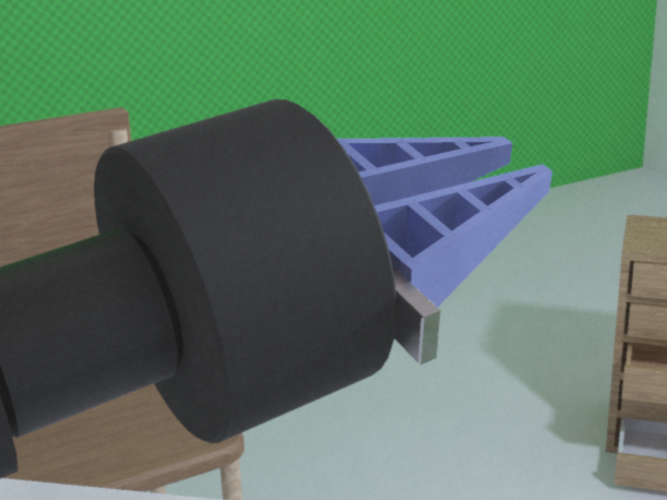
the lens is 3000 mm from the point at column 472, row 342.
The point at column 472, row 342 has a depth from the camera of 3000 mm.
